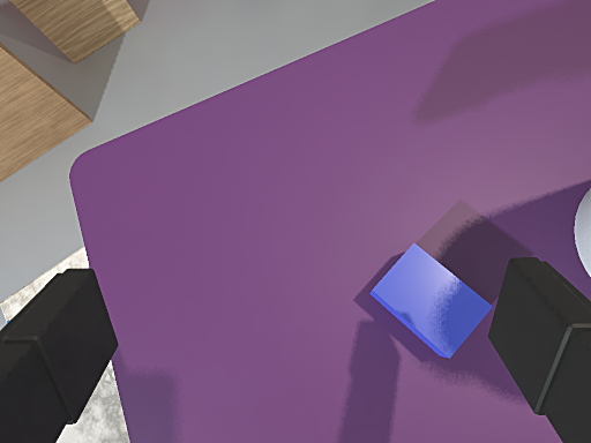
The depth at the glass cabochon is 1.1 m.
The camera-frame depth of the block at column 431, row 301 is 0.15 m.
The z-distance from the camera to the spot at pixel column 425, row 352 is 0.161 m.
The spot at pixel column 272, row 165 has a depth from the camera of 0.193 m.
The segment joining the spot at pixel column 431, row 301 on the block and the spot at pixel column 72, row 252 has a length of 1.336 m.
